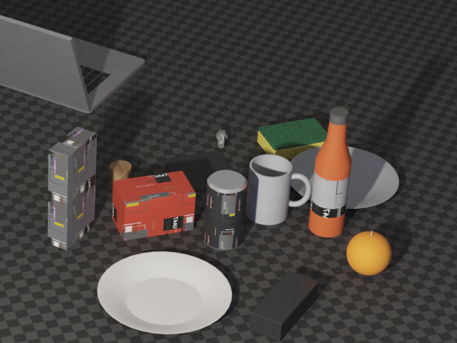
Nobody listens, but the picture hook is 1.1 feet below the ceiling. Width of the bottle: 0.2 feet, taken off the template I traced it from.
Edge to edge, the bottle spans 0.2 feet.
